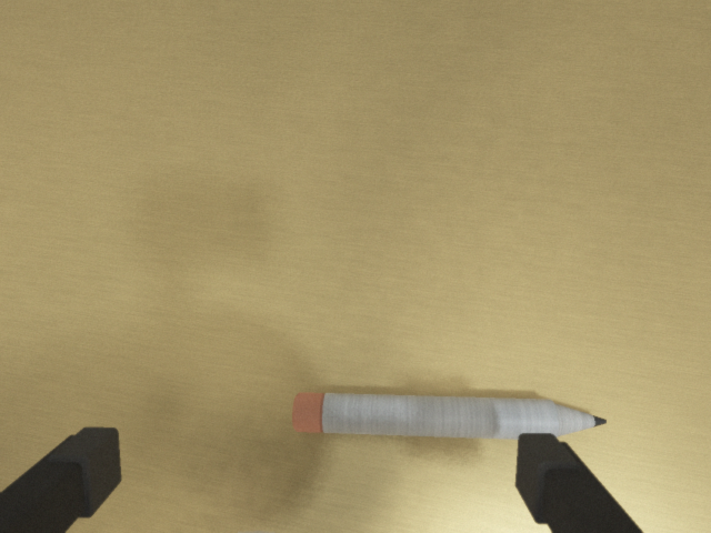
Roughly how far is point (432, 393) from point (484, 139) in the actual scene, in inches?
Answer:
4.5 inches
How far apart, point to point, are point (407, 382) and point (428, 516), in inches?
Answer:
1.8 inches
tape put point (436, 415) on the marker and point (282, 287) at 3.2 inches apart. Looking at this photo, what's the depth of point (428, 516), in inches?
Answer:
6.5 inches
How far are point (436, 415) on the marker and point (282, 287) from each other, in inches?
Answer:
3.2 inches
